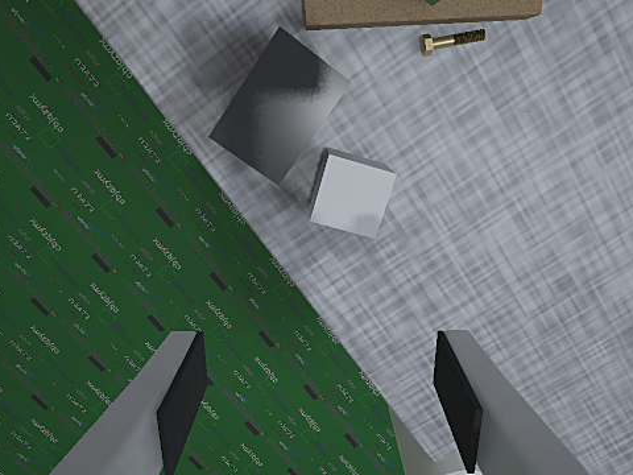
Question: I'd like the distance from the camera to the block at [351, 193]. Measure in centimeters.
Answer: 30.3

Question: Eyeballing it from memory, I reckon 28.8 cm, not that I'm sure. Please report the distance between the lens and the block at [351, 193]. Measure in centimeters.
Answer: 30.3

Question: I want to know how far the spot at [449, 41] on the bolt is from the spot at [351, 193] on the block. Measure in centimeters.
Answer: 12.5

